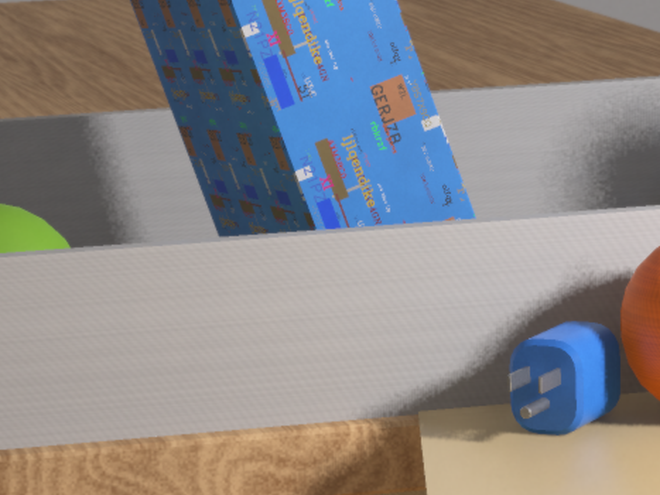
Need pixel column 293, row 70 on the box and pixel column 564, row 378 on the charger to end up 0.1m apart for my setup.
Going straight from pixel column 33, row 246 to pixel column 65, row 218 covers 0.3m.
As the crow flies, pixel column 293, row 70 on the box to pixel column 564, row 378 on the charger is 0.2m.
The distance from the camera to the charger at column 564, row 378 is 1.4m.
